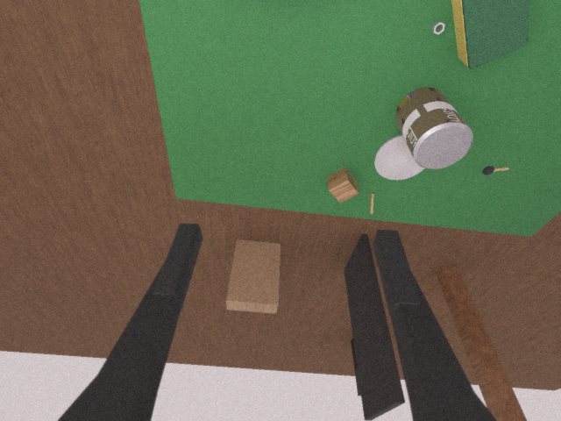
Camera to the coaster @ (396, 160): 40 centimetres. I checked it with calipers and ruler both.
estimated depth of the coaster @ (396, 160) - 40 centimetres.
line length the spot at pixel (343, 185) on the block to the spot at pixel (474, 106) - 17.6 centimetres.
